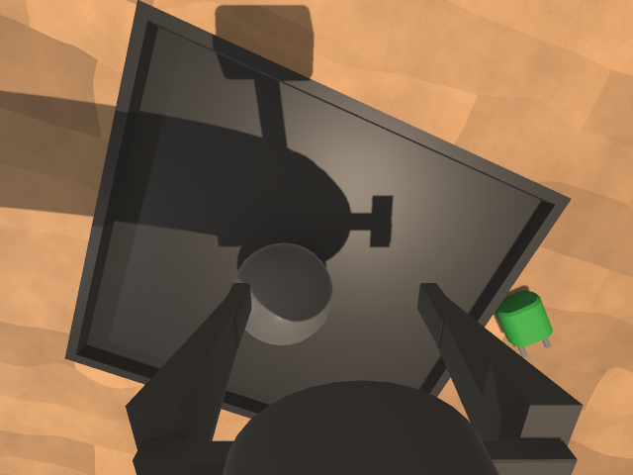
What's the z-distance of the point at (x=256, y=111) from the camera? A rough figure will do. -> around 0.21 m
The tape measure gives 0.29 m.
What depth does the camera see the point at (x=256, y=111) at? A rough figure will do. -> 0.29 m
